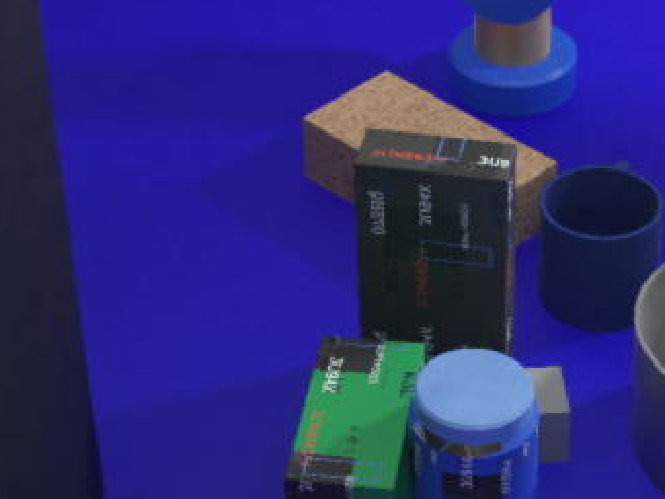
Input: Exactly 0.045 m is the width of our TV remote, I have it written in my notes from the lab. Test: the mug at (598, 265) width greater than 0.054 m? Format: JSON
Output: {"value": true}
